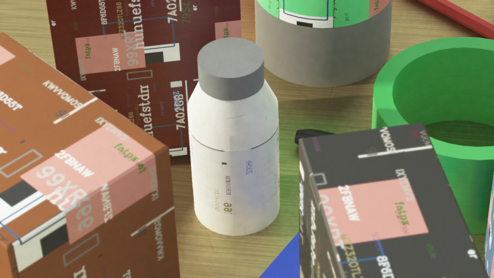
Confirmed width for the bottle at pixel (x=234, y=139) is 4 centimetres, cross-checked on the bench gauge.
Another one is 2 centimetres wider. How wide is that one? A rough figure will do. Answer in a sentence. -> It works out to 6 centimetres.
